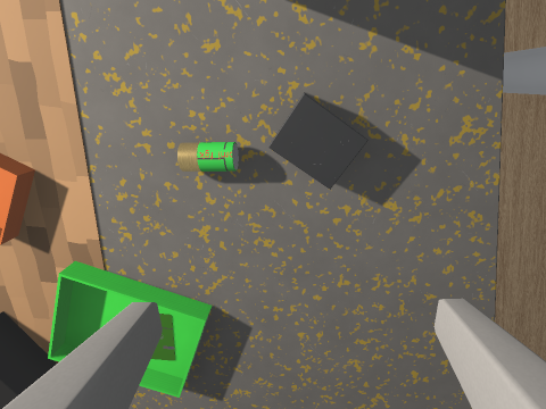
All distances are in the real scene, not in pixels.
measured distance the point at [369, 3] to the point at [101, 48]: 11.2 inches
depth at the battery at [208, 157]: 14.2 inches
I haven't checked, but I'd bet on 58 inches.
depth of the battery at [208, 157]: 14.2 inches
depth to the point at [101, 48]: 14.3 inches
